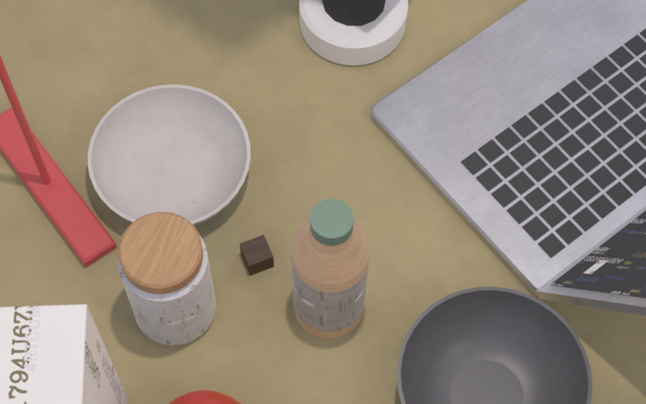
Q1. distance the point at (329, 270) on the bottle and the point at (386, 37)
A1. Around 277 mm

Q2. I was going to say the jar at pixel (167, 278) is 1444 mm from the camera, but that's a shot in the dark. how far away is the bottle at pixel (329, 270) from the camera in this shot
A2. Around 882 mm

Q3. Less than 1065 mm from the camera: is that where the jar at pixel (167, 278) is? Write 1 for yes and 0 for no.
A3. 1

